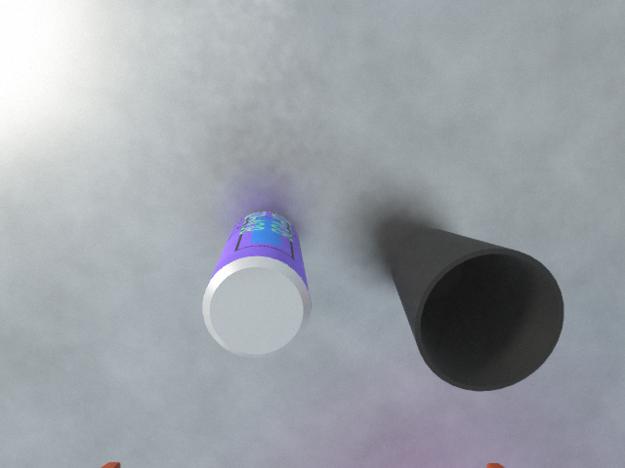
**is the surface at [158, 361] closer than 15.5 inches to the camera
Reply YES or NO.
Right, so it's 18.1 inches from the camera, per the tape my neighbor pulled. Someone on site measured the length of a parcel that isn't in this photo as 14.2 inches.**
NO

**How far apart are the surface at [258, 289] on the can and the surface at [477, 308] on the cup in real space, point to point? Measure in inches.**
8.7 inches

